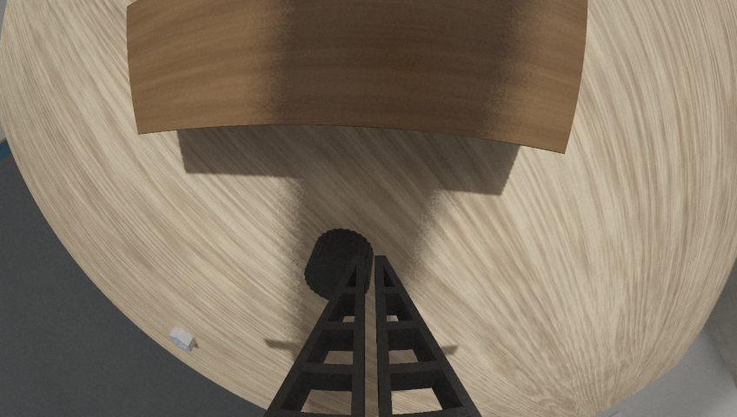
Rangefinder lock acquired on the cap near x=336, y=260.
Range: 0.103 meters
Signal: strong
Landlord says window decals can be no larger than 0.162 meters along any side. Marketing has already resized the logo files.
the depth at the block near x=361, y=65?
Approx. 0.058 meters.
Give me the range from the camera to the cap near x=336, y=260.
0.103 meters.
